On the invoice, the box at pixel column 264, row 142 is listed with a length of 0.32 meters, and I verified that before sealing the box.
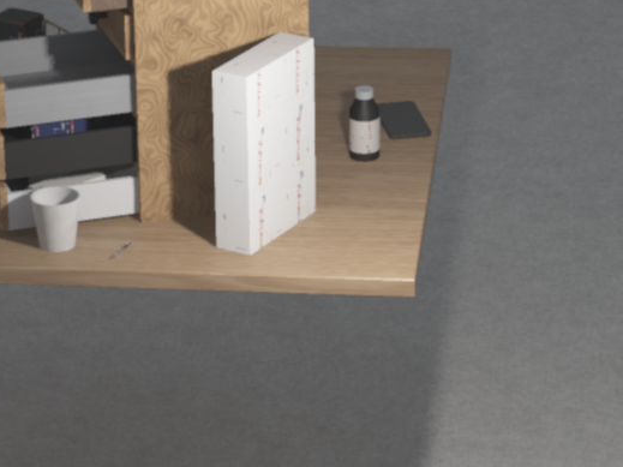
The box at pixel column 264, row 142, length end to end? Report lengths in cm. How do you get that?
True size ~ 32.0 cm (your figure)
There's nothing to calculate: the length is 32.0 cm.
